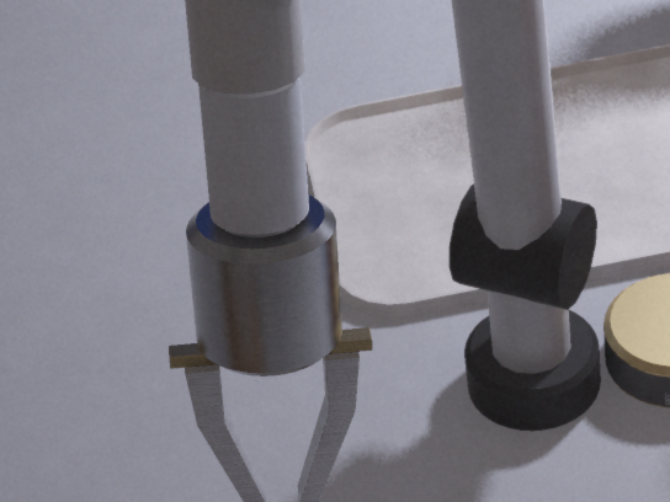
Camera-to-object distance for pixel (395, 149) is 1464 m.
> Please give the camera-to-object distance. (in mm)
I think there's been a mix-up: it looks like 1464 mm, not 1464 m.
